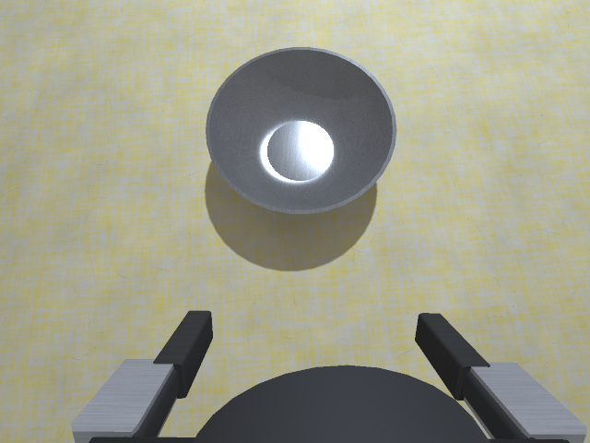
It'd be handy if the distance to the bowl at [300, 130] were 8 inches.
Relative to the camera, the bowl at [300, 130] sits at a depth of 10 inches.
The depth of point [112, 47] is 11 inches.
